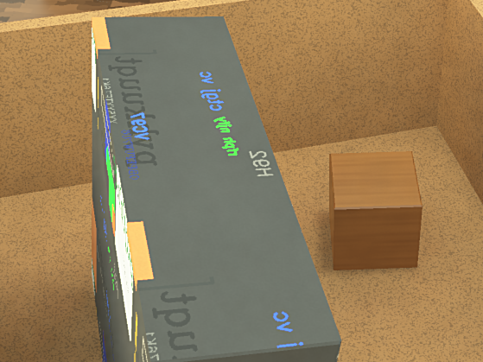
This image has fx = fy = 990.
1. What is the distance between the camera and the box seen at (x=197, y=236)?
The depth of the box seen at (x=197, y=236) is 354 millimetres.
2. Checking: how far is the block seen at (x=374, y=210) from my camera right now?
The z-distance from the camera to the block seen at (x=374, y=210) is 547 millimetres.
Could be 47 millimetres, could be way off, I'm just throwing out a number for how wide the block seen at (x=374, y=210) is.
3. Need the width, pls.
Edge to edge, the block seen at (x=374, y=210) spans 51 millimetres.
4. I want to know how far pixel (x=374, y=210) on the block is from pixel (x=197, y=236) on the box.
The direct distance between pixel (x=374, y=210) on the block and pixel (x=197, y=236) on the box works out to 205 millimetres.
